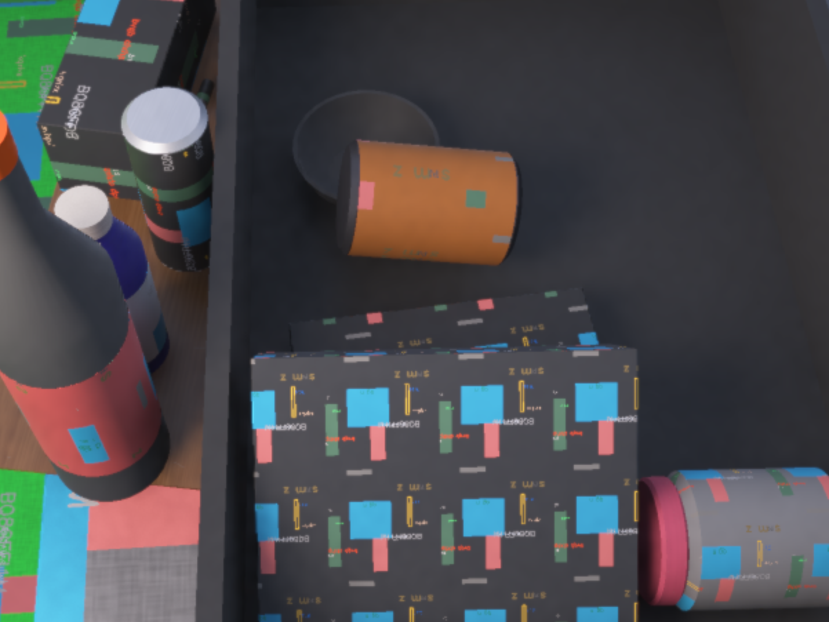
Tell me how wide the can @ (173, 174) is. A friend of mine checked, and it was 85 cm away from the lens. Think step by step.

Depth ≈ 85.0 cm (as stated)
Edges: (138, 190), (212, 170)
Apparent span = √((212 − 138)² + (190 − 170)²) = 77 px
Focal length ≈ 1110 px
Physical span = depth × apparent span / focal length = 85.0 × 77 / 1110 = 5.9 cm
